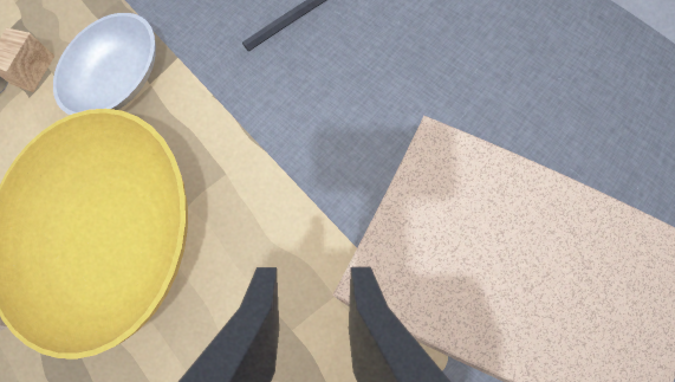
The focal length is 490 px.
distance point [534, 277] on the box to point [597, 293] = 1.1 in
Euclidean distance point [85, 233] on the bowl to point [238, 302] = 4.4 in
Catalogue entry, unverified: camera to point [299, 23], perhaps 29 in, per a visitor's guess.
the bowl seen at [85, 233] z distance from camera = 11.2 in
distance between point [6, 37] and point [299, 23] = 9.3 in
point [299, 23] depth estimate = 12.4 in
